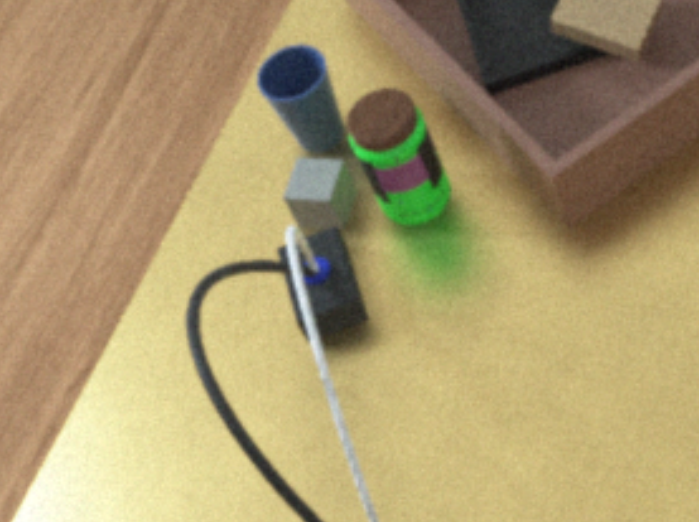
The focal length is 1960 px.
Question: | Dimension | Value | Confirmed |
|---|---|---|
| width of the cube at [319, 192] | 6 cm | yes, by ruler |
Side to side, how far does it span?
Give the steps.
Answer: Real span ≈ 6.0 cm (as stated)
No estimate is needed, so the answer is 6.0 cm.
